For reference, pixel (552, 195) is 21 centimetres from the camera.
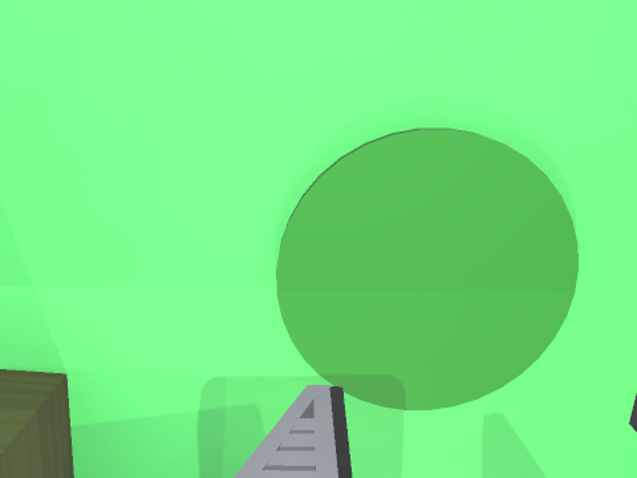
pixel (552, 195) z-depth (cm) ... 21
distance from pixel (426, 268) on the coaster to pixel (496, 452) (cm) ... 10.6
